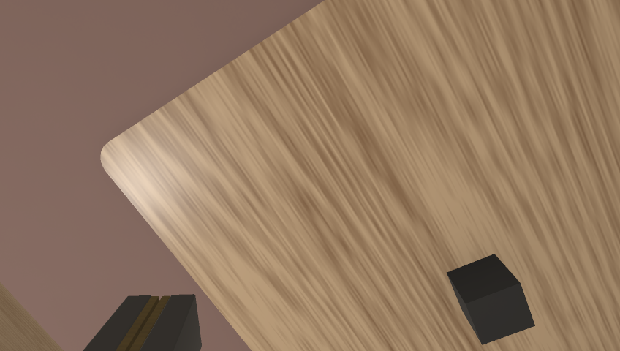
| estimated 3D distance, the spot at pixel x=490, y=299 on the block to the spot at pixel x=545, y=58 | 11.7 centimeters |
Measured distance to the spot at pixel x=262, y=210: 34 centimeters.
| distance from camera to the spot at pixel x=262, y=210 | 34 centimeters |
